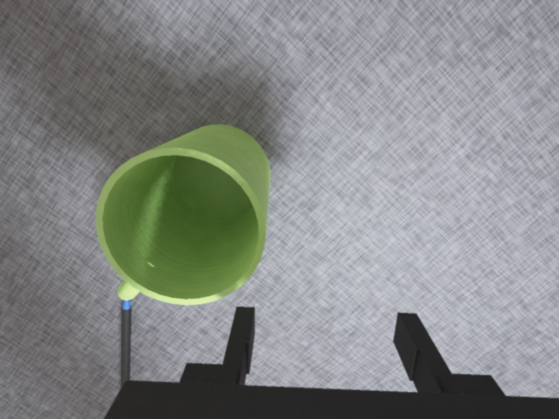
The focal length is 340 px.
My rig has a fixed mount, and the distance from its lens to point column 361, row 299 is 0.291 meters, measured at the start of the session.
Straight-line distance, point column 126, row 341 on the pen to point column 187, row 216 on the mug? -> 0.136 meters
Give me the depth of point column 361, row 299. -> 0.291 meters
